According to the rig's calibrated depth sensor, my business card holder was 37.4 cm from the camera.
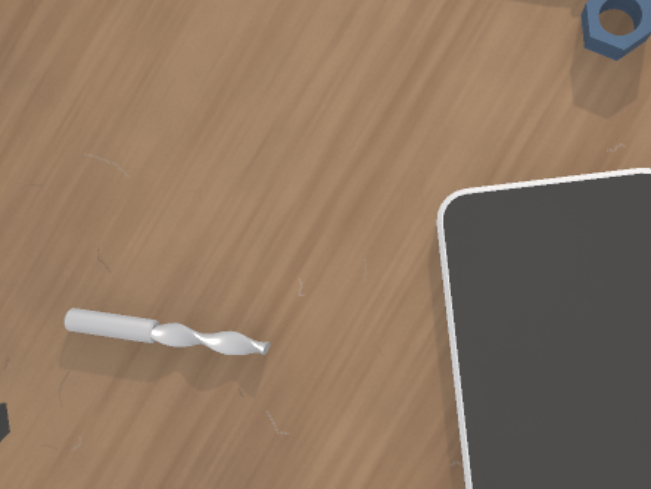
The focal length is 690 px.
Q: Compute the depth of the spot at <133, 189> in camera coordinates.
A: 24.6 cm
